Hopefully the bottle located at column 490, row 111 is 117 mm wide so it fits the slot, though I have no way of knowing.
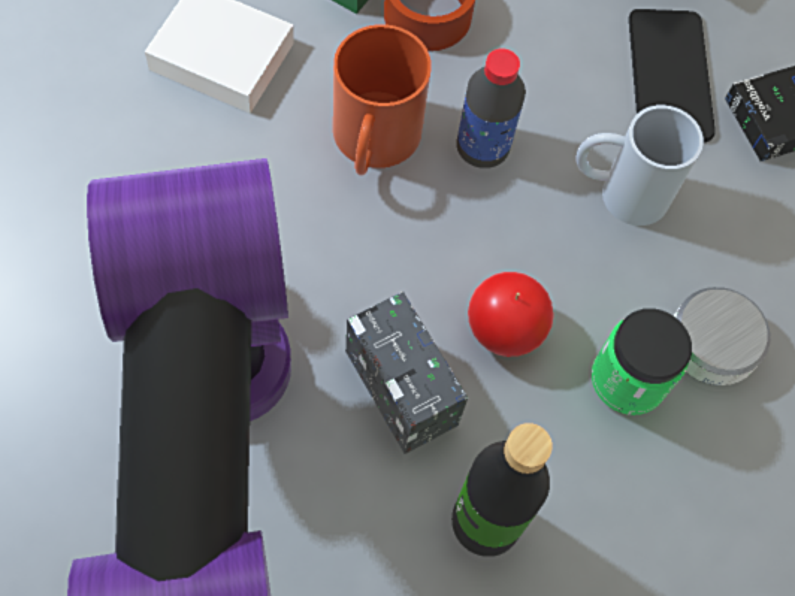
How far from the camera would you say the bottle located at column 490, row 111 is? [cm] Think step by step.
True span ≈ 5.2 cm
Edge pixels: (465, 100), (519, 115)
Apparent span = √((519 − 465)² + (115 − 100)²) = 56 px
Focal length ≈ 1160 px
Depth = focal length × true span / apparent span = 1160 × 5.2 / 56 = 107.7 cm
